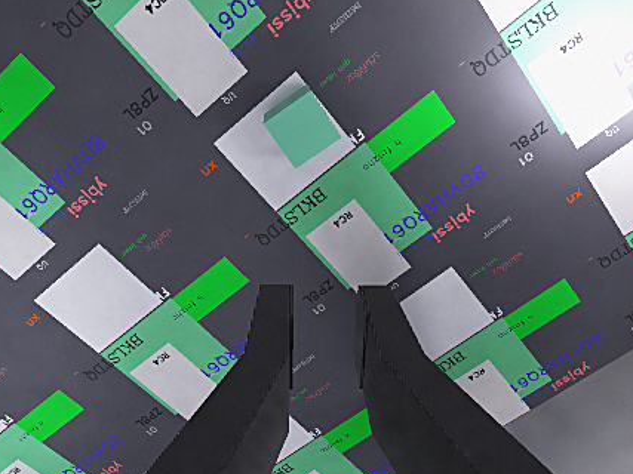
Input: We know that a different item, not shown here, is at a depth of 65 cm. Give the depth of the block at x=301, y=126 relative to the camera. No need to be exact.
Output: Its depth is about 35 cm.
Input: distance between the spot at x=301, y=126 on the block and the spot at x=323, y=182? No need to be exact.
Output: Close to 7 cm.
